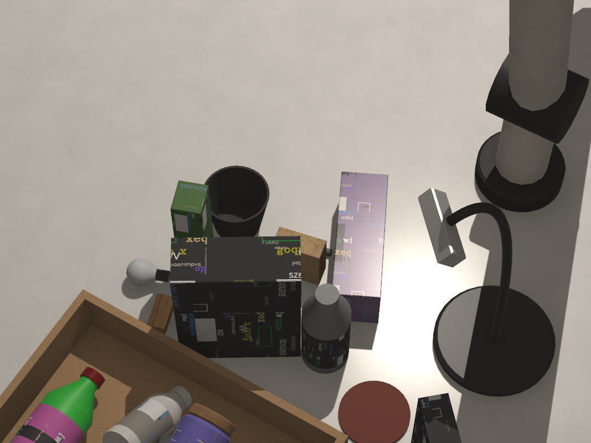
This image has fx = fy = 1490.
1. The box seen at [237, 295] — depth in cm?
183 cm
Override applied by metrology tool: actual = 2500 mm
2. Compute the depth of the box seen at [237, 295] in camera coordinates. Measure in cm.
250 cm
